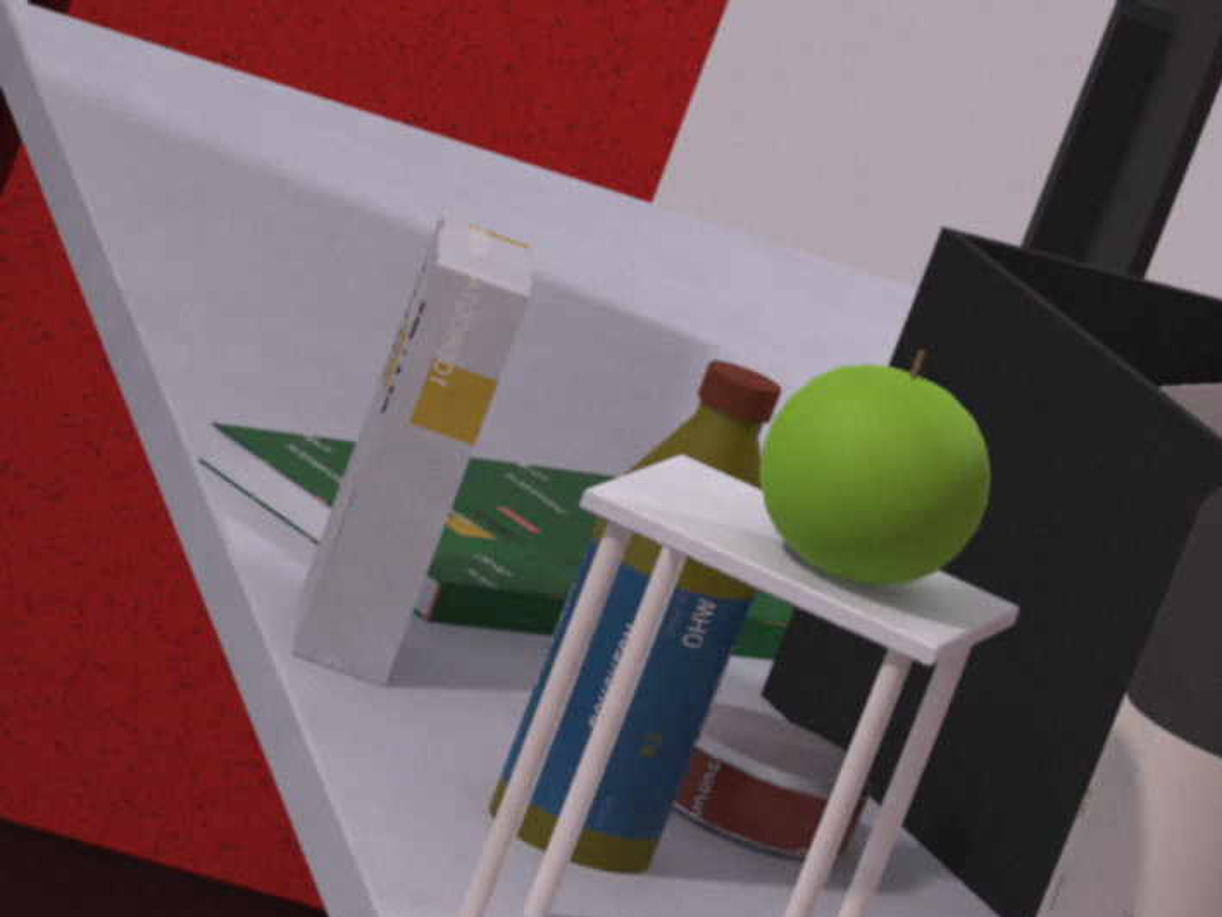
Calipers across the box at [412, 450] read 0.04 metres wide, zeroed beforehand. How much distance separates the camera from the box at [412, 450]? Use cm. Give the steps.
Physical span = 4.0 cm, as given
Edge pixels: (360, 431), (465, 470)
Span in the image = sqrt((465 - 360)^2 + (470 - 431)^2) = 112 px
Focal length: about 7780 px
Depth = focal length * physical span / span in the image = 7780 * 4.0 / 112 = 277.9 cm
